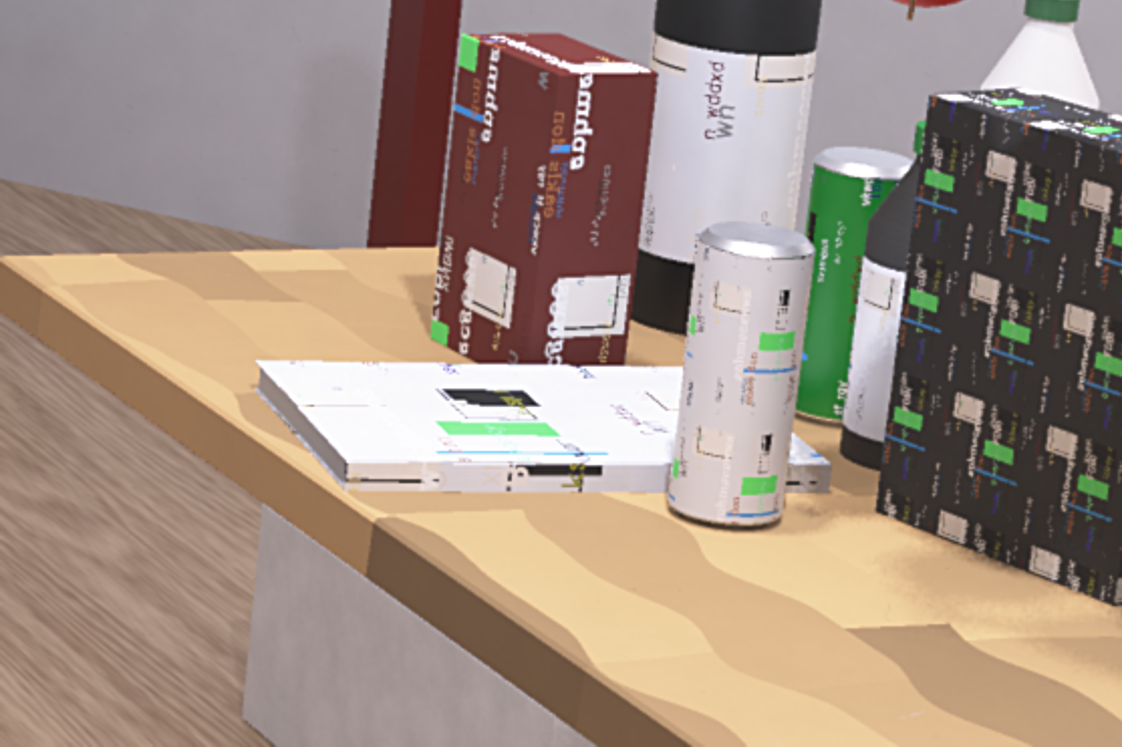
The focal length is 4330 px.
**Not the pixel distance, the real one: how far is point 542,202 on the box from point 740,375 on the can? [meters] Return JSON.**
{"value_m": 0.23}

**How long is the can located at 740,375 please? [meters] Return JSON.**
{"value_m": 0.14}

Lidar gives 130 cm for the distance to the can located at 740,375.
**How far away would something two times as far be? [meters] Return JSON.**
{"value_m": 2.6}

